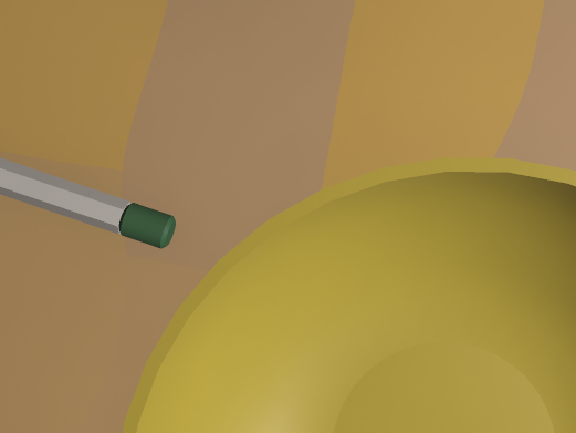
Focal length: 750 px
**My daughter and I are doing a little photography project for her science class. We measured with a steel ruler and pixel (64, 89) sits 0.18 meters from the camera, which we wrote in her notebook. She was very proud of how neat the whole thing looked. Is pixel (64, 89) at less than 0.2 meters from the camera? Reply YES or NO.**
YES

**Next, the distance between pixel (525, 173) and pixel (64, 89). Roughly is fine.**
approx. 0.11 meters

